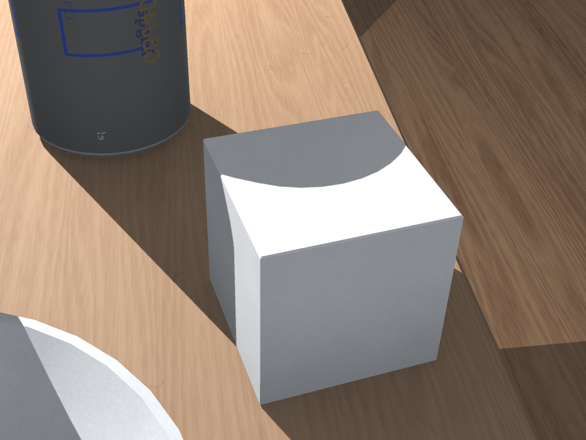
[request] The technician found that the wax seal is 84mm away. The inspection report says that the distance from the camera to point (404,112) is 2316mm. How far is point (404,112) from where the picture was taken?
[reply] 2316mm
